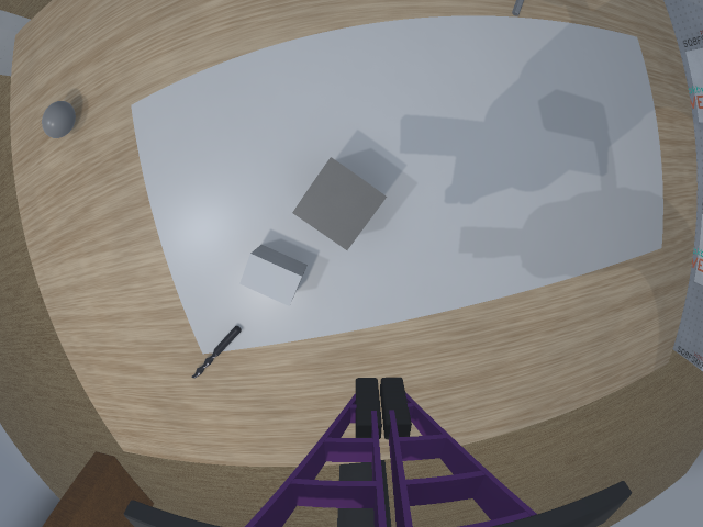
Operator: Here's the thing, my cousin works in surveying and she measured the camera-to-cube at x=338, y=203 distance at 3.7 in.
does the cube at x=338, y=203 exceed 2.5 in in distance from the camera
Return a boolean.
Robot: True
